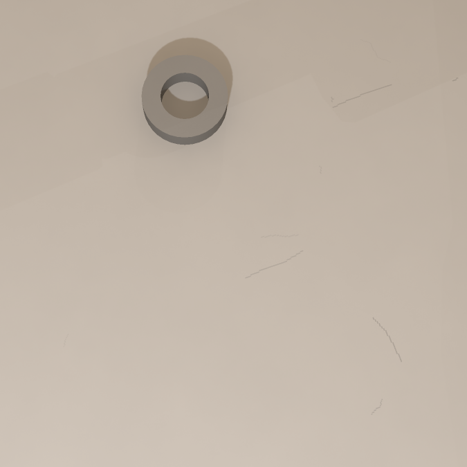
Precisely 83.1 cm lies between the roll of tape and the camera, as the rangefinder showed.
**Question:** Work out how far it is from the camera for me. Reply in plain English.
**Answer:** The distance between the lens and the roll of tape is 83.1 cm.

